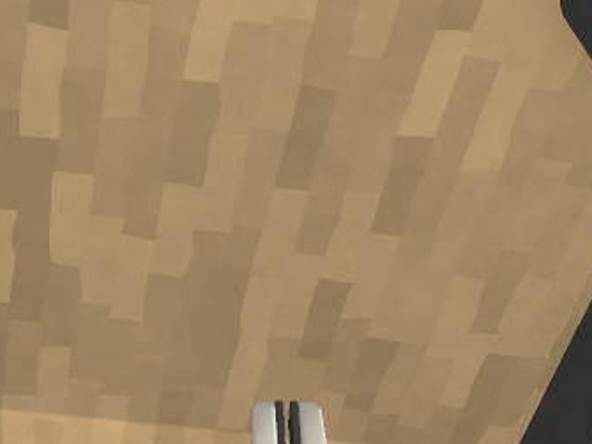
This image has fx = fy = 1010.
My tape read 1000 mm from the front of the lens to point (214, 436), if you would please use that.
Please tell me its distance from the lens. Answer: 1000 mm
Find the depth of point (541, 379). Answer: 983 mm
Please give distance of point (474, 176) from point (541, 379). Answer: 257 mm
